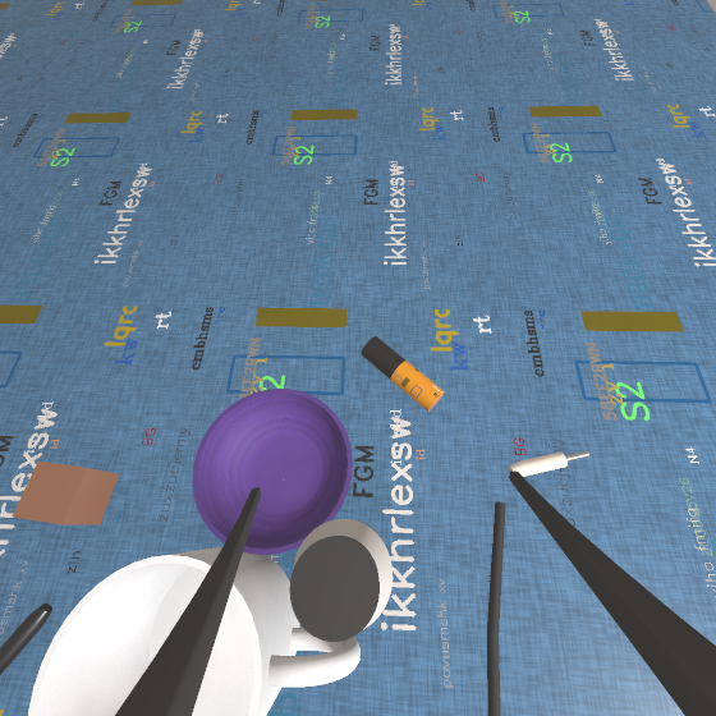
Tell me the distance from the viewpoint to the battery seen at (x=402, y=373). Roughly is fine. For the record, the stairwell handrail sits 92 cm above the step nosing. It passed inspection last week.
Approx. 26 cm
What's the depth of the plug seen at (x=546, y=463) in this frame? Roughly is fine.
Approx. 24 cm
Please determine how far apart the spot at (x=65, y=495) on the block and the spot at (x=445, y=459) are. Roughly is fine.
Approx. 24 cm
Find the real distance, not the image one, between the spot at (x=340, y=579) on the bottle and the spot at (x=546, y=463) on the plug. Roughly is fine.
Approx. 17 cm
